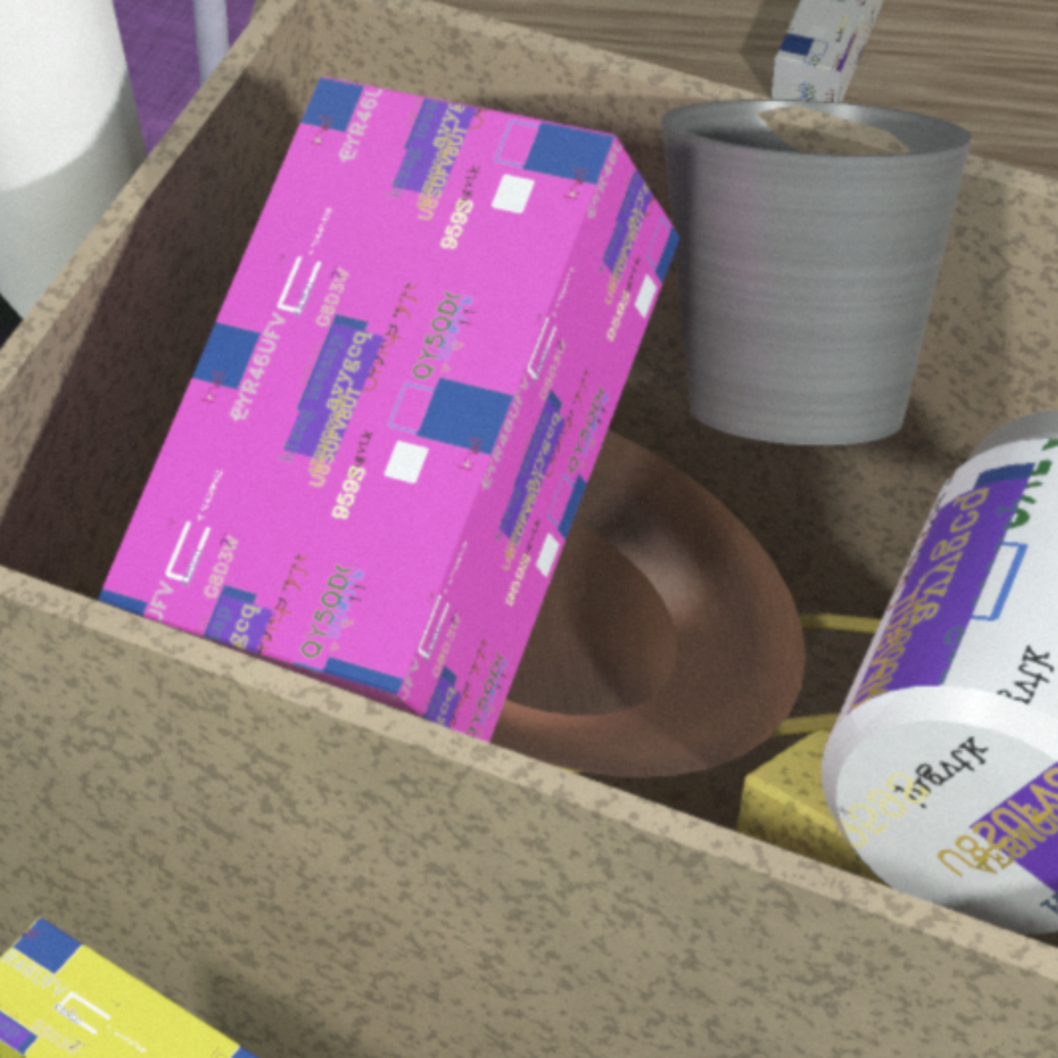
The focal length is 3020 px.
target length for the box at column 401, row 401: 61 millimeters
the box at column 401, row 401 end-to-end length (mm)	160
